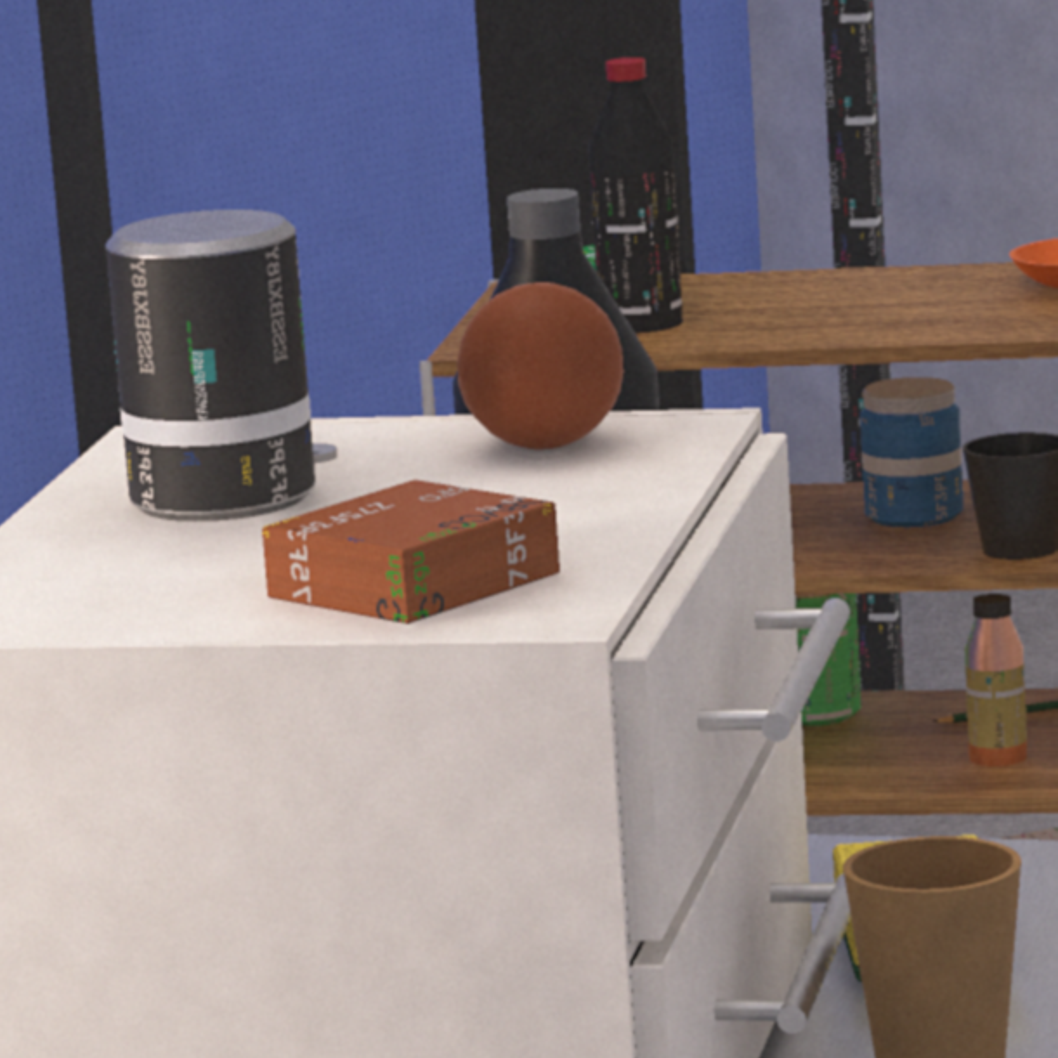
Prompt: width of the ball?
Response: 0.2 ft

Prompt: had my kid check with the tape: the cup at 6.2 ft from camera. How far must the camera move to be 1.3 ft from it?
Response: 4.9 ft

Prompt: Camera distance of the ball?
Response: 6.4 ft

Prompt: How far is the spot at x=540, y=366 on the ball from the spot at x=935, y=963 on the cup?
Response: 0.9 ft

